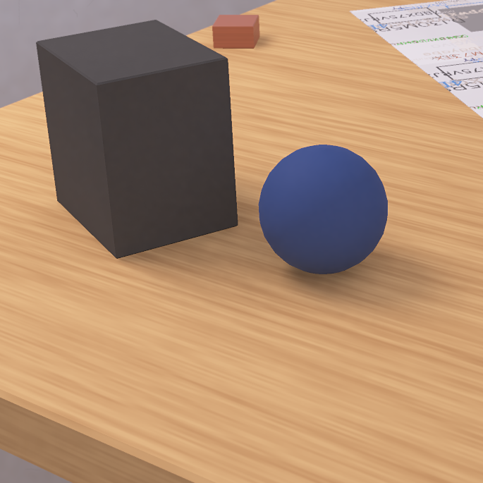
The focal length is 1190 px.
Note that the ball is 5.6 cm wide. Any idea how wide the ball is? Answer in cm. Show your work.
Real size ≈ 5.6 cm (from the question)
Answer: 5.6 cm
